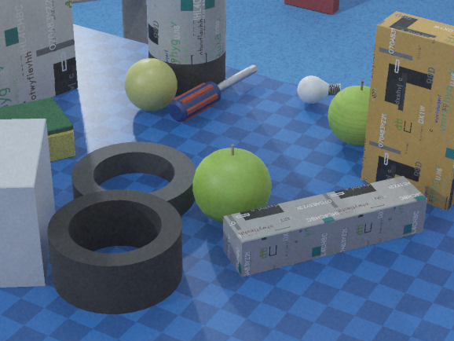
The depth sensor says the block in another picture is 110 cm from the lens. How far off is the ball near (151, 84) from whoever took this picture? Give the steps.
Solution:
Physical size ≈ 5.6 cm
Edge pixels: (132, 66), (169, 103)
Apparent size = sqrt((169 - 132)^2 + (103 - 66)^2) = 52 px
Focal length ≈ 980 px
Depth = focal length * physical size / apparent size = 980 * 5.6 / 52 = 105.5 cm
